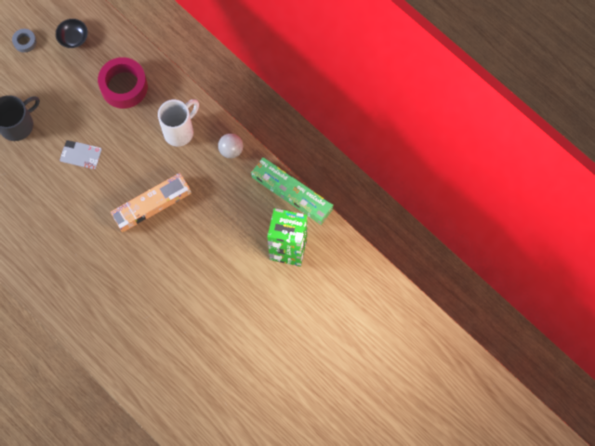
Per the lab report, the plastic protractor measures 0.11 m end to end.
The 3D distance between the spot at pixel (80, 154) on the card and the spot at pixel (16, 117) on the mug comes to 0.18 m.
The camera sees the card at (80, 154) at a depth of 2.74 m.
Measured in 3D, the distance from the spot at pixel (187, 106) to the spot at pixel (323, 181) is 0.8 m.
